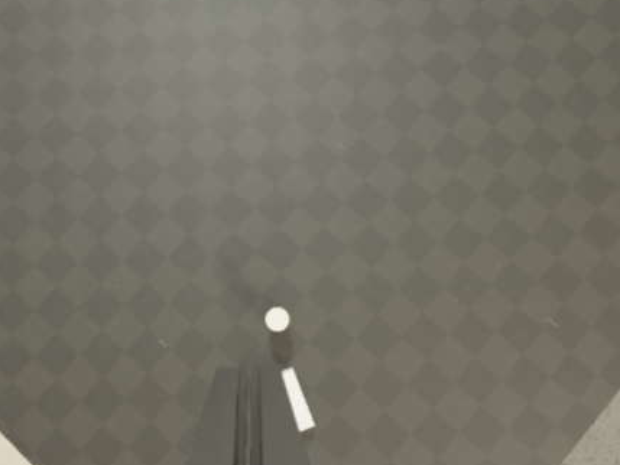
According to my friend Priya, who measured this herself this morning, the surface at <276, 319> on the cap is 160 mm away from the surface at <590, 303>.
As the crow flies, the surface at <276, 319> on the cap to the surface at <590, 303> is 160 mm.
